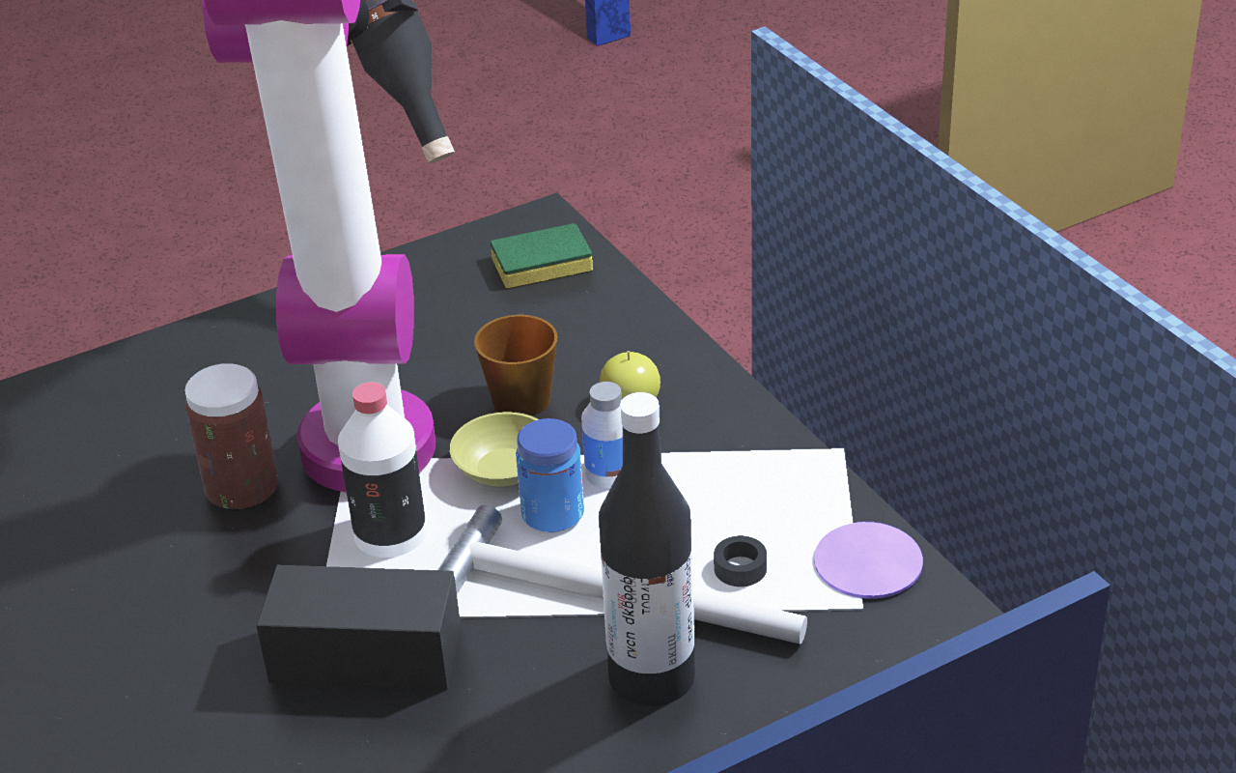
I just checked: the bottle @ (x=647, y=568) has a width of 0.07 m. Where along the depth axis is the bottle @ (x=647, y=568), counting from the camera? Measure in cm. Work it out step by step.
Actual size = 7.0 cm (from the question)
Edge pixels: (600, 550), (691, 547)
Size in the image = sqrt((691 - 600)**2 + (550 - 547)**2) = 91 px
Focal length ~ 1960 px
Depth = focal length * actual size / size in the image = 1960 * 7.0 / 91 = 150.8 cm
